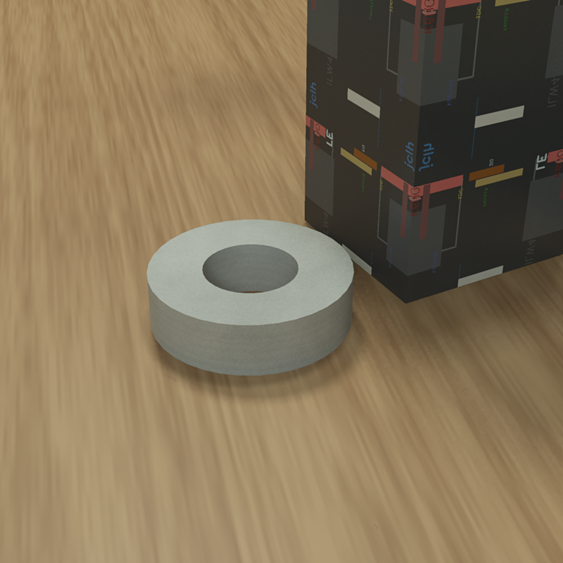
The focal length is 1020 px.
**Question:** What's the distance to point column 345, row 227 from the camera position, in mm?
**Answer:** 376 mm, roughly.

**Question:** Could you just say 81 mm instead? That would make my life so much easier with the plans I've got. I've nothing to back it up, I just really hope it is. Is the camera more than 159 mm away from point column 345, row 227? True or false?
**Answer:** True

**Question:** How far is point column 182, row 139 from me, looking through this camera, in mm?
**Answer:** Roughly 475 mm.

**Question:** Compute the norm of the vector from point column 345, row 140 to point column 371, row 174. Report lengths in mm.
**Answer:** About 19 mm.

